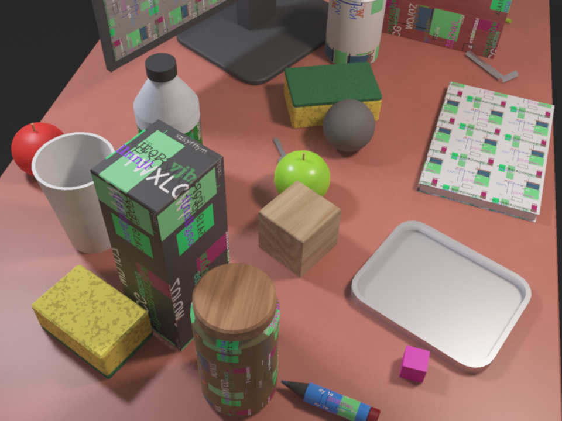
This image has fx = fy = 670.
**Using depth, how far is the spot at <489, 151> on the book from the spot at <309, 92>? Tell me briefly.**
Looks like 22.7 cm.

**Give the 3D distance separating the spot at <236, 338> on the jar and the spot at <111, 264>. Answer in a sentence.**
The distance is about 25.5 cm.

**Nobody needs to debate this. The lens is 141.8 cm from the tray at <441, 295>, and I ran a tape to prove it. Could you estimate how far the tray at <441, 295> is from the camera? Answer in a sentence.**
It's 141.8 cm.

